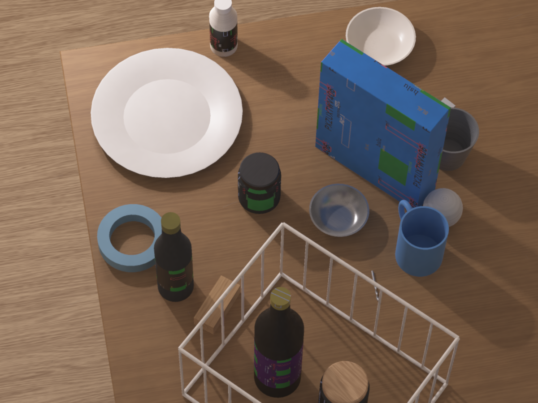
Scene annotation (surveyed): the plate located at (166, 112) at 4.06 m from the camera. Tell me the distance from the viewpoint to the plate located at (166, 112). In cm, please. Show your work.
Depth = 406.0 cm (your figure)
So the depth is 406.0 cm.
